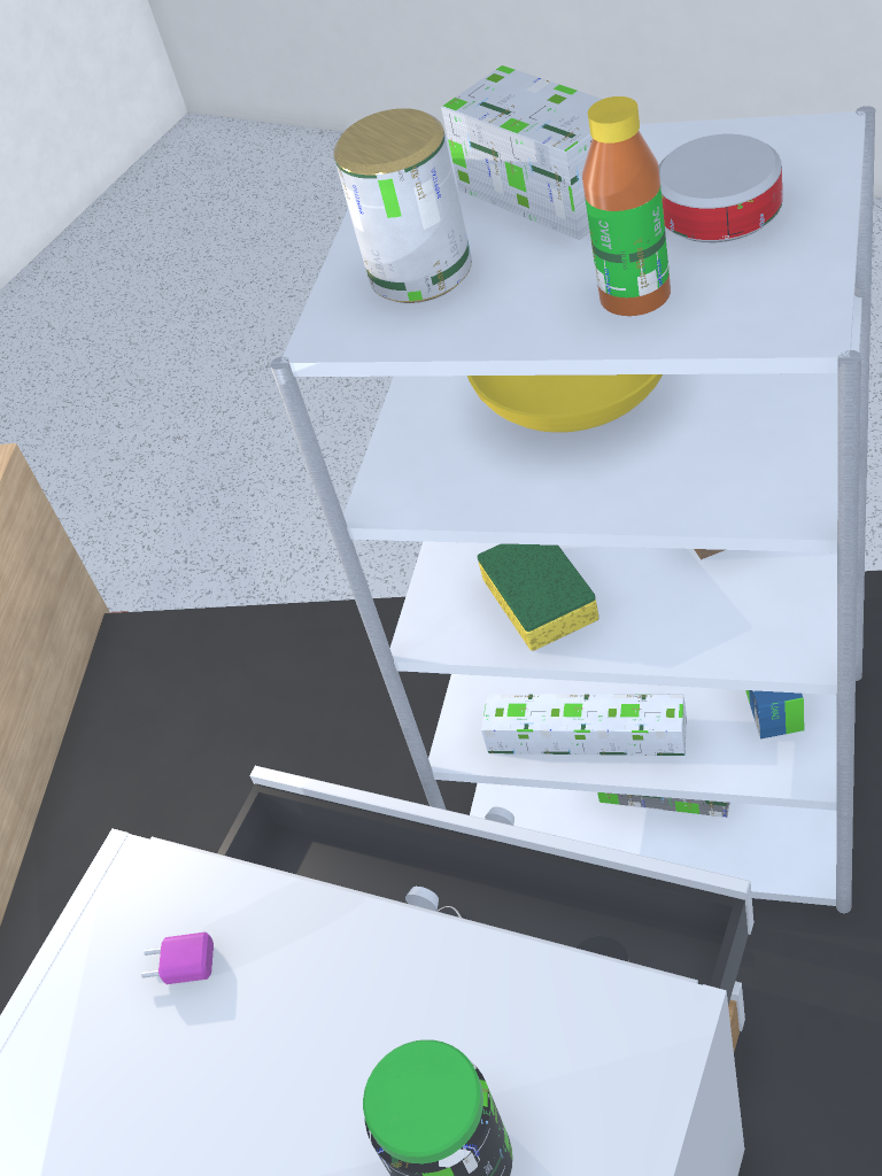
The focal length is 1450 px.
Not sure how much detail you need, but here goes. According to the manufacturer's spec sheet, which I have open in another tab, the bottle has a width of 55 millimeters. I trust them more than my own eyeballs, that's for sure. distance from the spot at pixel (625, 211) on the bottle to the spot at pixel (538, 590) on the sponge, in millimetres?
Approx. 460 millimeters.

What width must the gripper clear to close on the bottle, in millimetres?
55 millimeters.

